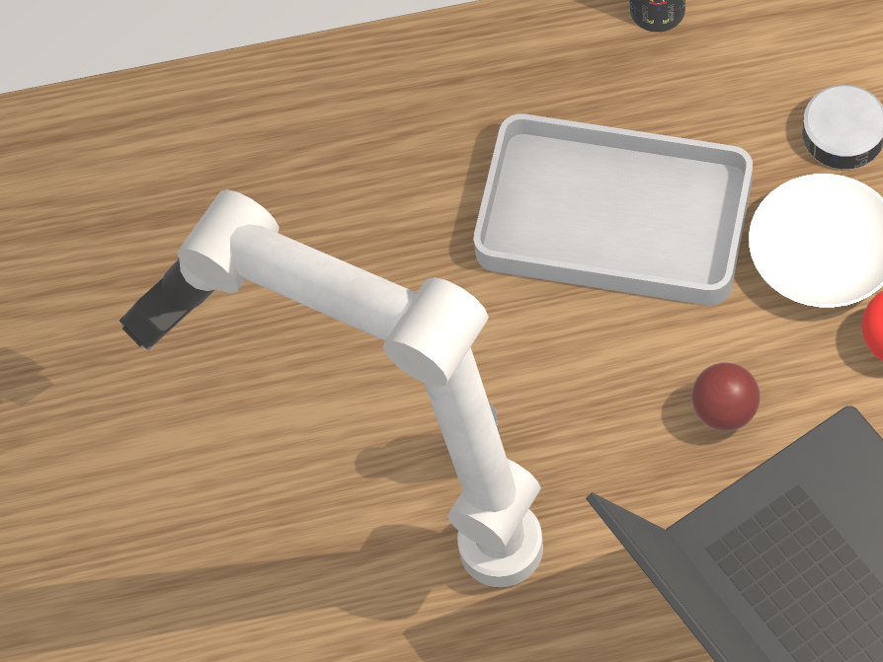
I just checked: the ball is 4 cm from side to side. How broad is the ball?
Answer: 4 cm
